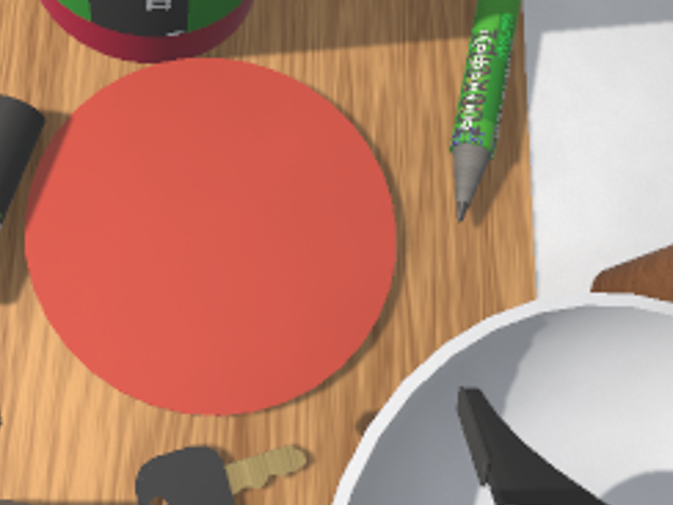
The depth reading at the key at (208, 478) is 183 mm.
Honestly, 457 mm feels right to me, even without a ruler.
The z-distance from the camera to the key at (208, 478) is 183 mm.
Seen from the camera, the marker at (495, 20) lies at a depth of 222 mm.
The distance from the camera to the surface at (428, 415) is 183 mm.
